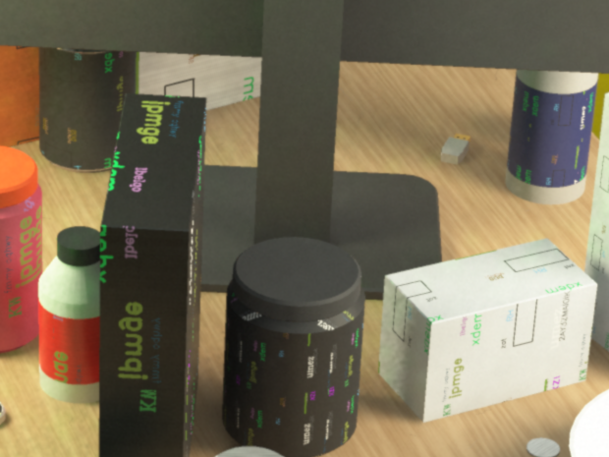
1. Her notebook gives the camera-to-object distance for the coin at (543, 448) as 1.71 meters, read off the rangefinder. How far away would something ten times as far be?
That comes to 17.1 meters.
